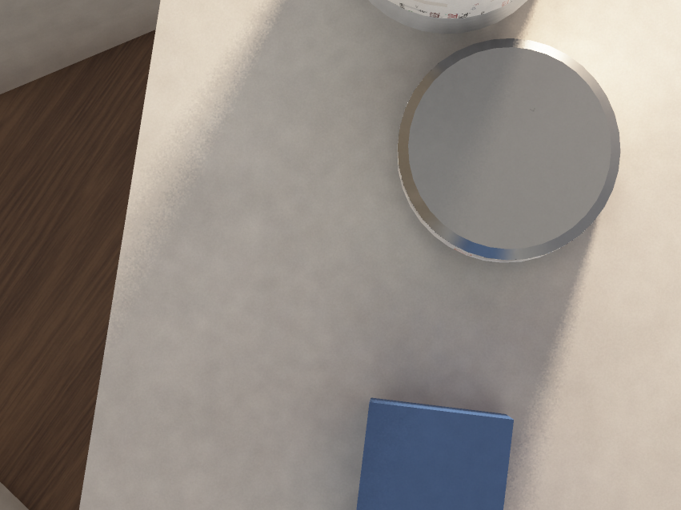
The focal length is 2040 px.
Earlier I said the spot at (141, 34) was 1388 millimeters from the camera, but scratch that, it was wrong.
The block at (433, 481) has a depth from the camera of 751 millimeters.
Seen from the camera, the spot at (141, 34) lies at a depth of 1421 millimeters.
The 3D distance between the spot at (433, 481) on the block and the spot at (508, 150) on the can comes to 128 millimeters.
